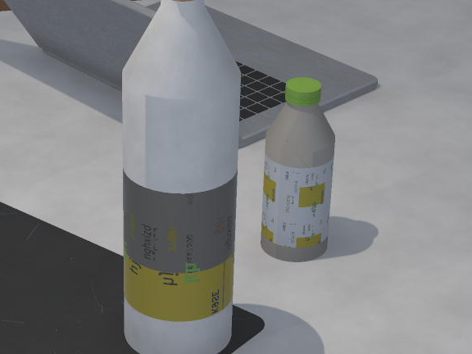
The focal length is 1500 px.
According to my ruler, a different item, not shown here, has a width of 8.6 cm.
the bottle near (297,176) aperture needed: 6 cm
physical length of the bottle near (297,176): 17 cm
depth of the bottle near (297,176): 128 cm
